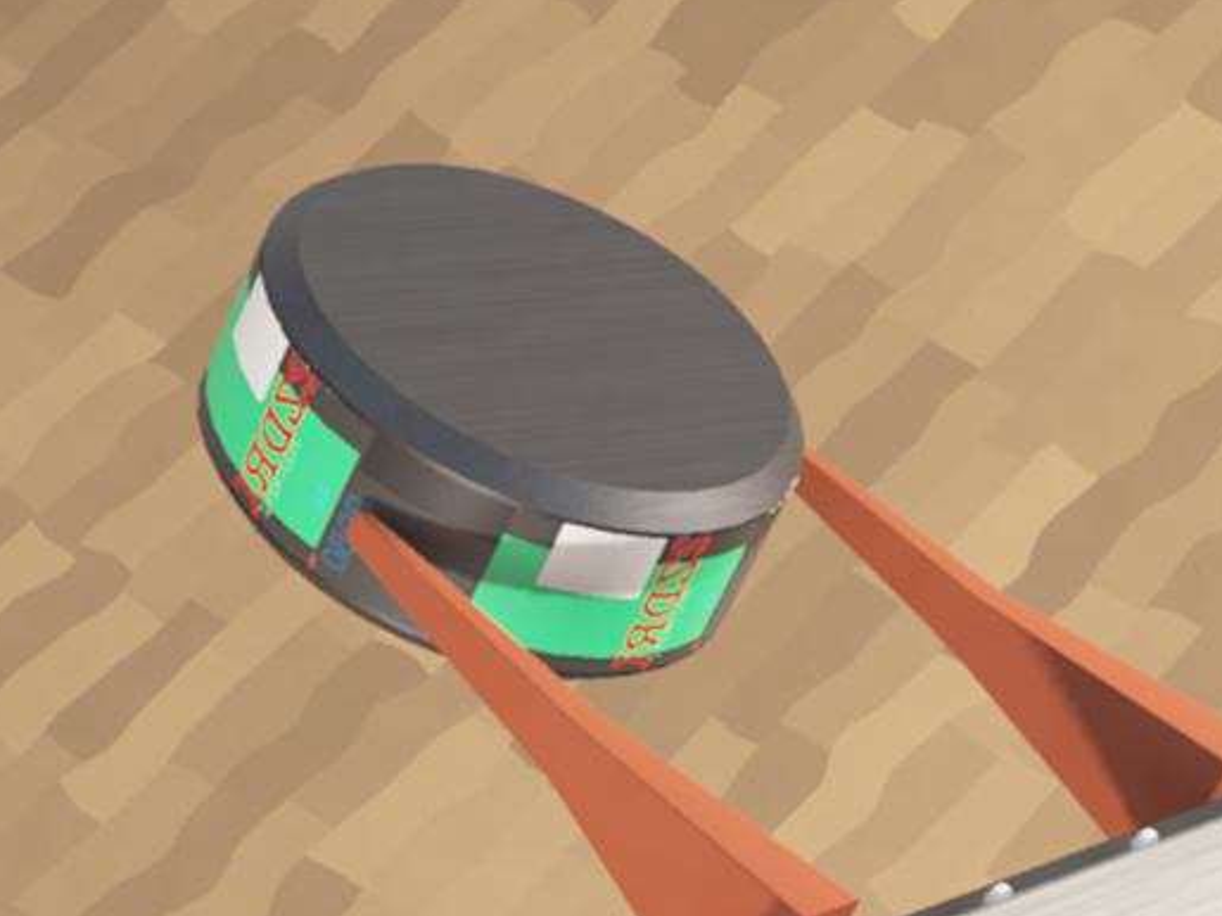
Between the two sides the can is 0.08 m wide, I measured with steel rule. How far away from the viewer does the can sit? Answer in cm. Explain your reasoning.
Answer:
Real size = 8.0 cm (given)
Endpoints: (237, 293), (757, 553)
Apparent size = √((757 − 237)² + (553 − 293)²) = 581 px
Focal length ≈ 5660 px
Depth = focal length × real size ÷ apparent size = 5660 × 8.0 ÷ 581 = 77.9 cm
